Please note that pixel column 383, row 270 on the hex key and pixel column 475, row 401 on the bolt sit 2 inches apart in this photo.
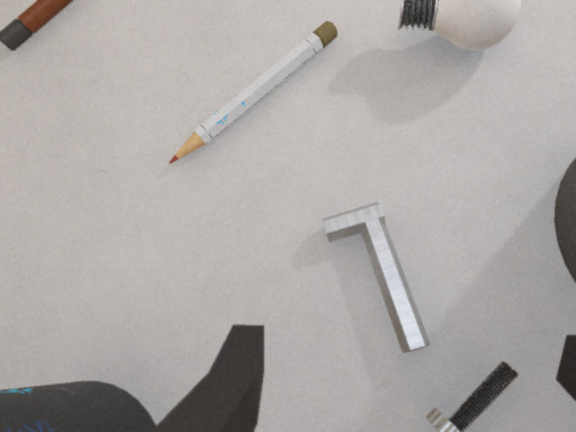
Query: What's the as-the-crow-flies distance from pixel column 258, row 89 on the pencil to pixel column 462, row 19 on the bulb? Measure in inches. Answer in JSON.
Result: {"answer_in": 3.5}
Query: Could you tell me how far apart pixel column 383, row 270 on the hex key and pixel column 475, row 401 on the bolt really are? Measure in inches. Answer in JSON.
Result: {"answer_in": 2}
